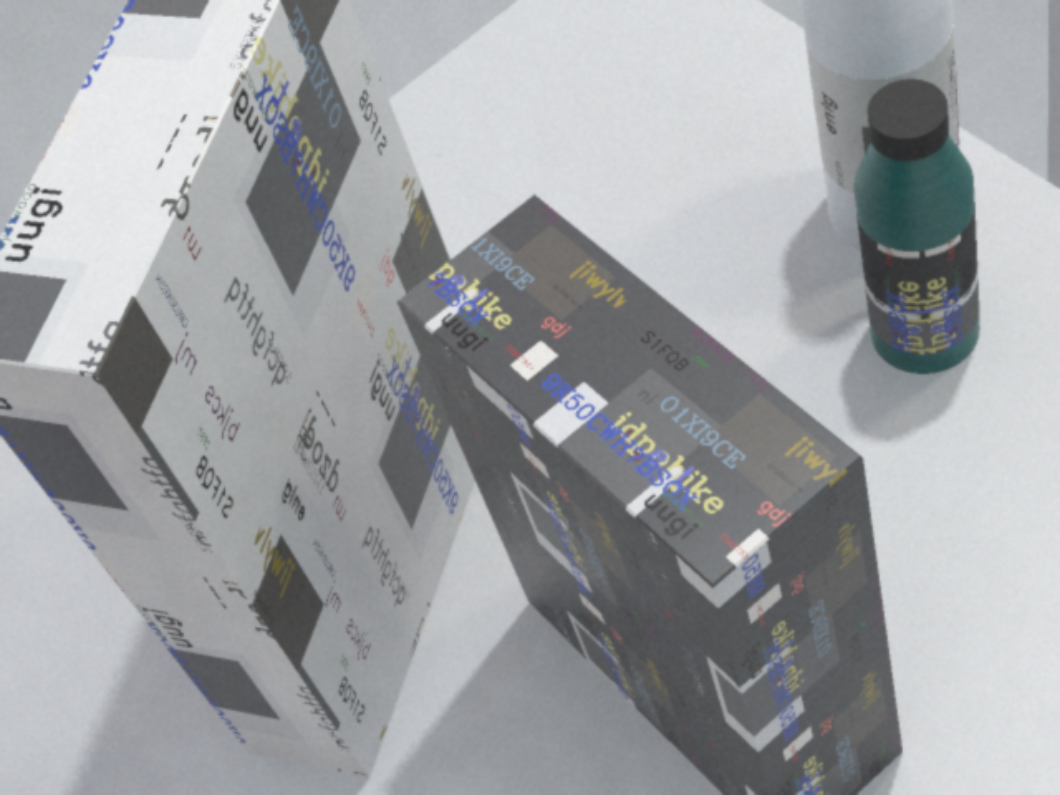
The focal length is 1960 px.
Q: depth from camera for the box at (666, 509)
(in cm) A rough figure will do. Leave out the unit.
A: 58
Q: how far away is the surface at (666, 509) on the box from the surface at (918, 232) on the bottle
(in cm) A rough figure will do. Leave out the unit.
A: 23
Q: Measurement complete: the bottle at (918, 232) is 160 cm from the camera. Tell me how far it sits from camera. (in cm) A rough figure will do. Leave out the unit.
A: 160
